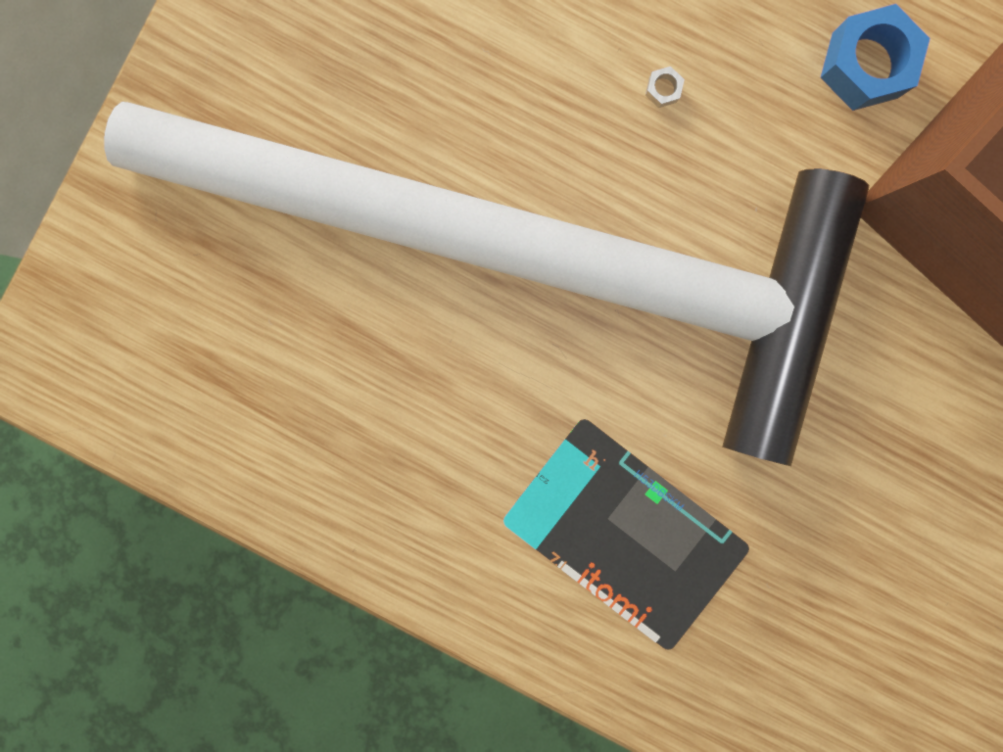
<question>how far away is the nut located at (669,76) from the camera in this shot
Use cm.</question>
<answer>Approximately 35cm.</answer>
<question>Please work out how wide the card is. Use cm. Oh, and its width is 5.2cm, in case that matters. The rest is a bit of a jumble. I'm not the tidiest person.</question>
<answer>5.2cm</answer>
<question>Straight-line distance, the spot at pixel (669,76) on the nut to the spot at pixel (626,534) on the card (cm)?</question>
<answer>17.6cm</answer>
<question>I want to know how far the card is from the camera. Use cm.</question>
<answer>The camera is 34.5cm from the card.</answer>
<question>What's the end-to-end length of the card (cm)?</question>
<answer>8.3cm end to end.</answer>
